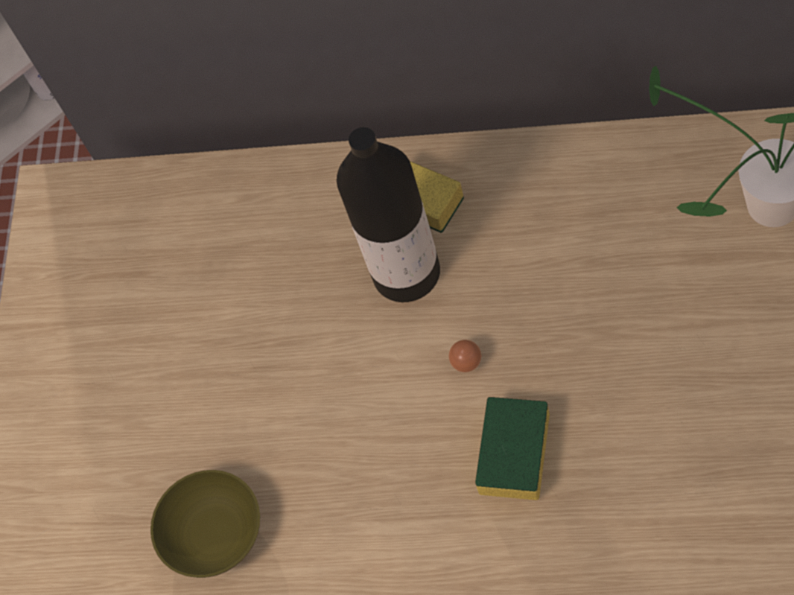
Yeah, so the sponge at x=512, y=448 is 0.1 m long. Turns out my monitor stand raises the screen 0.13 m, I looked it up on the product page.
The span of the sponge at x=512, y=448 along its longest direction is 0.1 m.
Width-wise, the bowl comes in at 0.1 m.
